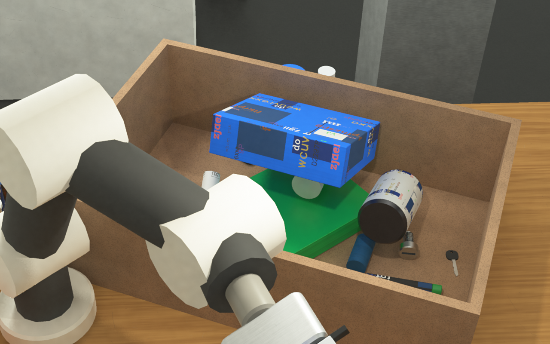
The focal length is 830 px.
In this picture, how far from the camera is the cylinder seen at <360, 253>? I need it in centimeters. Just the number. 123.5
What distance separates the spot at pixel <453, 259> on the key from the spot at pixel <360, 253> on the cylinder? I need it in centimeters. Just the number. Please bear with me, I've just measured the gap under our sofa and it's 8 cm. 15
